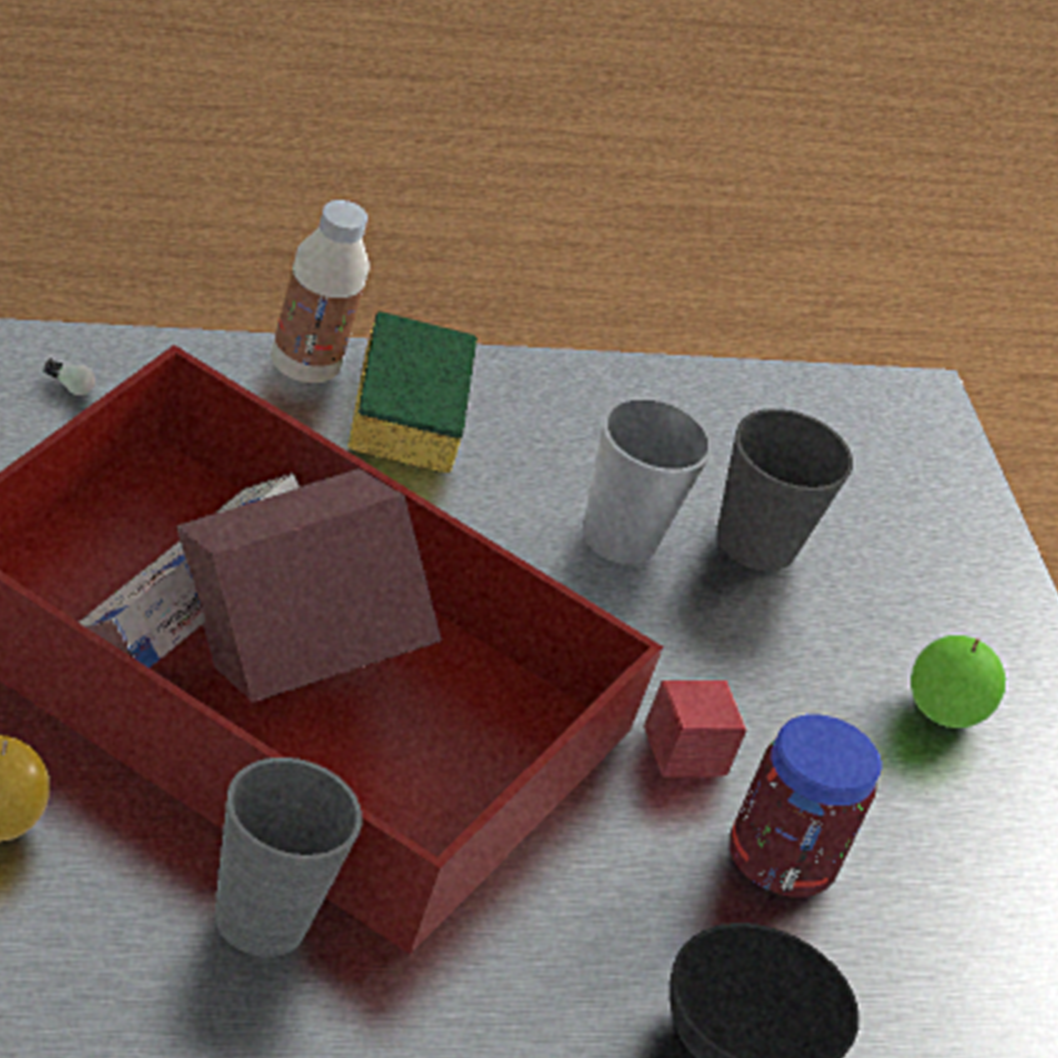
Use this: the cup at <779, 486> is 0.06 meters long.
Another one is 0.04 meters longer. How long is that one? 0.1 meters.
